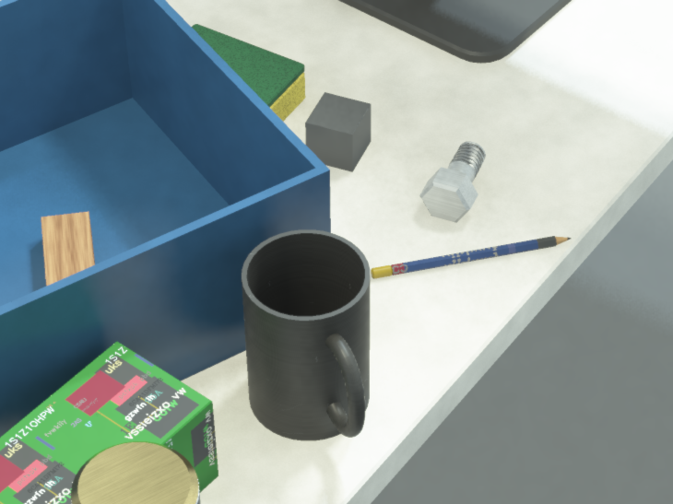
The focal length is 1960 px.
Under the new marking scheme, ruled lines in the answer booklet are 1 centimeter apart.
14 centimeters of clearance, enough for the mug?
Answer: Yes
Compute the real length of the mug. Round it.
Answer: 13 centimeters
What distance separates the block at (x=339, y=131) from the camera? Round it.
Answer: 132 centimeters
